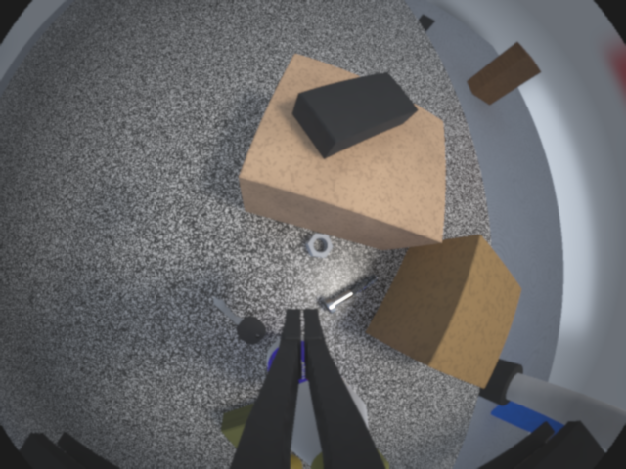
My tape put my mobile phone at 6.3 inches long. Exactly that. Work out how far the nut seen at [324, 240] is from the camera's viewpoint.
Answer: It's about 7.8 inches away.
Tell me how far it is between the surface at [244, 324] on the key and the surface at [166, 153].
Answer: Approximately 6.8 inches.
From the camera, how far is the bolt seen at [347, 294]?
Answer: That's 7.5 inches.
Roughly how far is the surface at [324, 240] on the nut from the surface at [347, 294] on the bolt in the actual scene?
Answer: They're about 2 inches apart.
